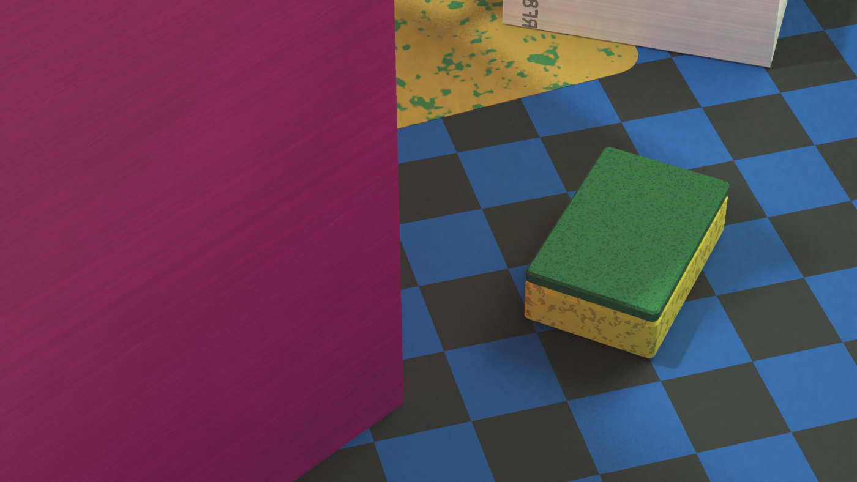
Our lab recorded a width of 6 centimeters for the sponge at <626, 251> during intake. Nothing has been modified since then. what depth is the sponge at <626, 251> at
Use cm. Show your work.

Actual size = 6.0 cm (your figure)
Edges: (561, 214), (692, 285)
Size in pixels = sqrt((692 - 561)^2 + (285 - 214)^2) = 149 px
Focal length ≈ 1960 px
Depth = focal length * actual size / size in pixels = 1960 * 6.0 / 149 = 78.9 cm
